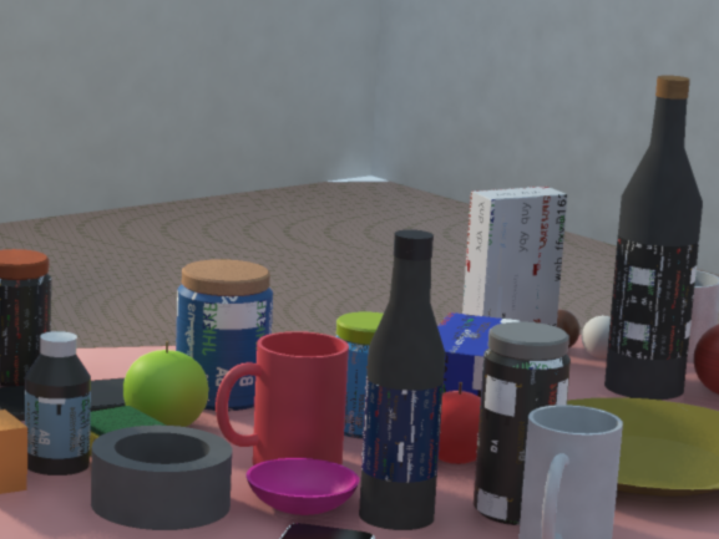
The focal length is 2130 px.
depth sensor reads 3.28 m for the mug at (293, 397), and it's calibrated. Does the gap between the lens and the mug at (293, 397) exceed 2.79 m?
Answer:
yes
